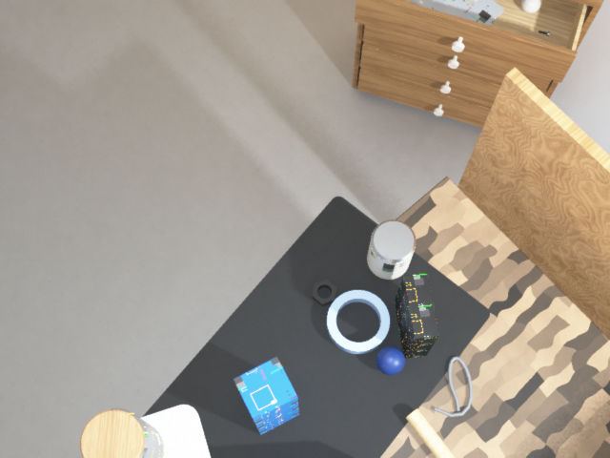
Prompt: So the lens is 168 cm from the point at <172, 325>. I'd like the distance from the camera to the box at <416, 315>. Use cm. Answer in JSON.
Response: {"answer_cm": 97}

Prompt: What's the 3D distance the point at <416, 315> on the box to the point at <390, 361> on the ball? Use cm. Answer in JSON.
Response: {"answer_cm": 9}

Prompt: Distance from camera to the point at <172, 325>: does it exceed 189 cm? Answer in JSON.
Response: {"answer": false}

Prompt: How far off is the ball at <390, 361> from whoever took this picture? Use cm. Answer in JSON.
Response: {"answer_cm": 103}

